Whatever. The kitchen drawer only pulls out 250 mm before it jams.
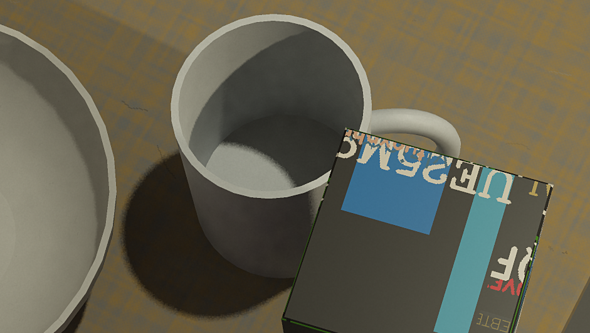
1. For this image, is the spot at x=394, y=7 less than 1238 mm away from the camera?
Yes.
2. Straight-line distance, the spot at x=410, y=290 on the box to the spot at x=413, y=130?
Approx. 154 mm.
